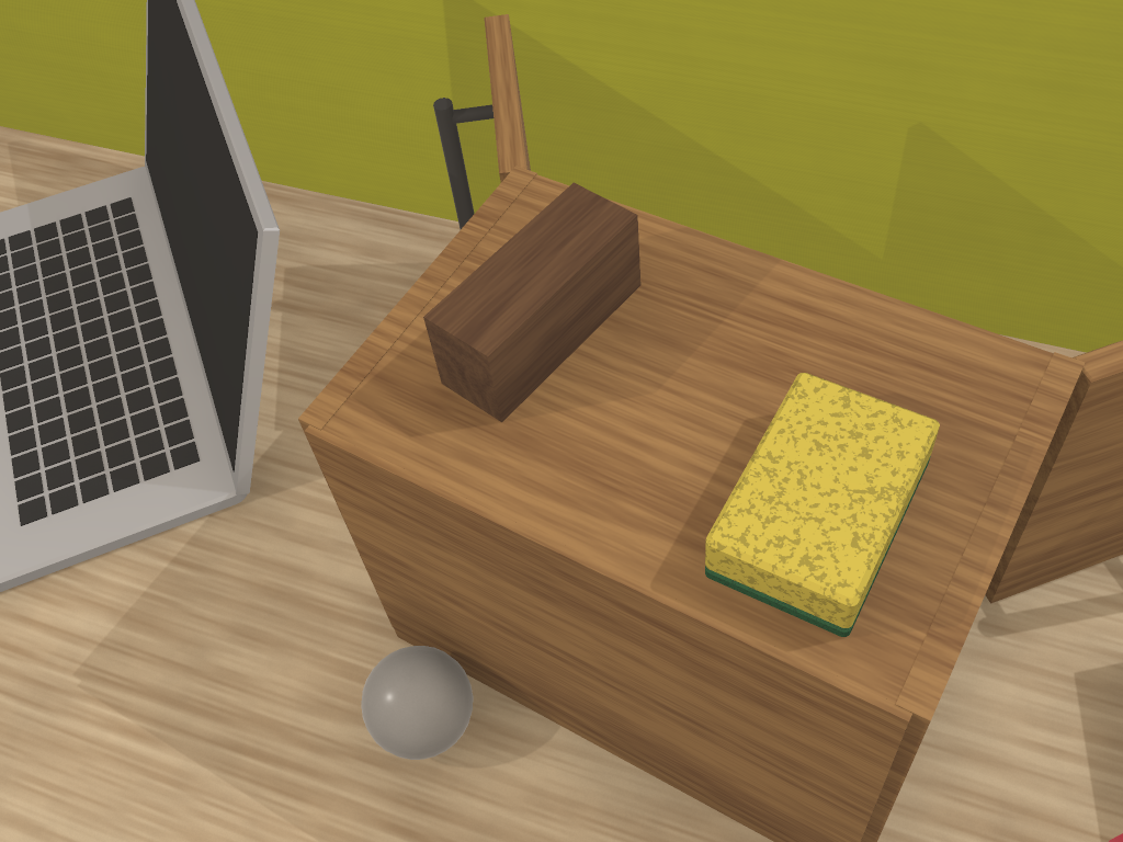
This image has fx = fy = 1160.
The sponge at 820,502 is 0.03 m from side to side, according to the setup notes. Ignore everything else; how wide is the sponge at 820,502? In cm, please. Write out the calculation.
Actual span = 3.0 cm (from the question)
So the width is 3.0 cm.
